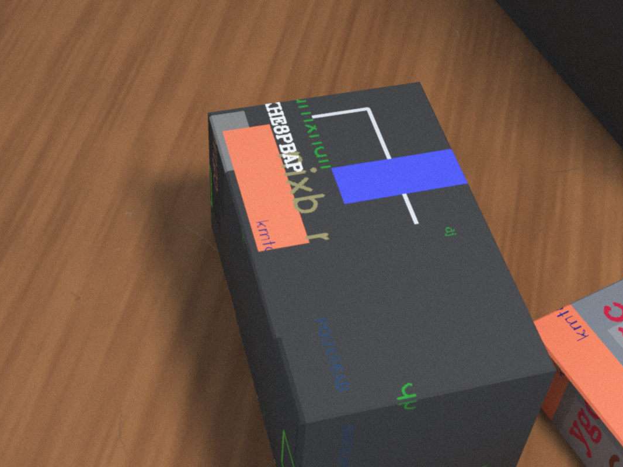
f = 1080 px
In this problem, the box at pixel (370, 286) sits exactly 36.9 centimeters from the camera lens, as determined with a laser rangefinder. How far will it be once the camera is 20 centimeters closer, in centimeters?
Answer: 16.9 centimeters
